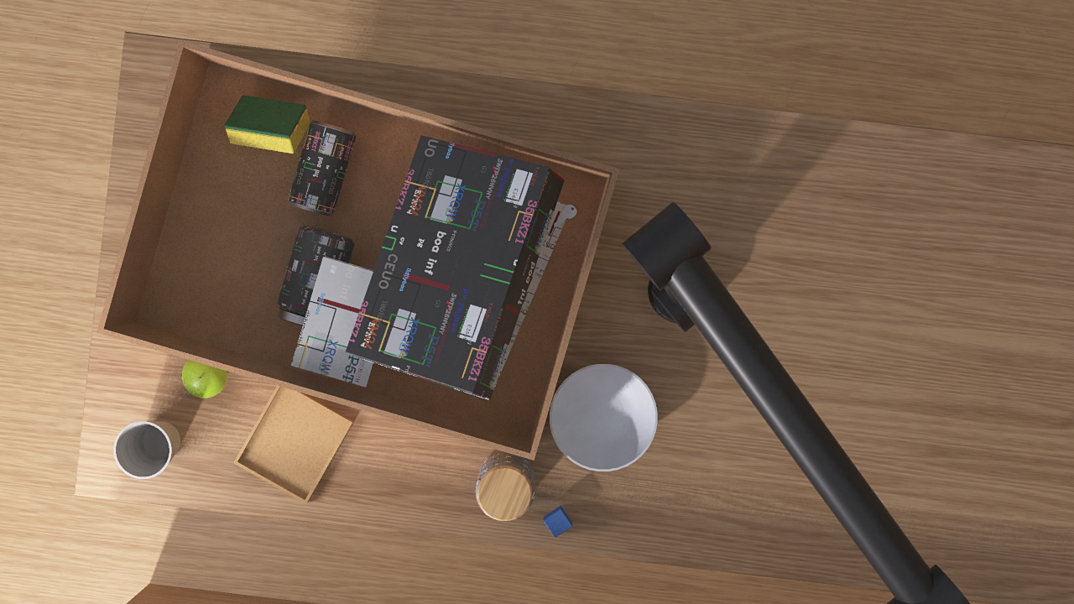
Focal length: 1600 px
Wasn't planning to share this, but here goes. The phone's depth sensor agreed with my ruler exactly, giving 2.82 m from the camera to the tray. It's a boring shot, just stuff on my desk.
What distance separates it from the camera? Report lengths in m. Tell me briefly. According to the information above, 2.82 m.
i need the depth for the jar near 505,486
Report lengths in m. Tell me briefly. The camera is 2.65 m from the jar near 505,486.
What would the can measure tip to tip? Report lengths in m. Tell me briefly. 0.15 m end to end.
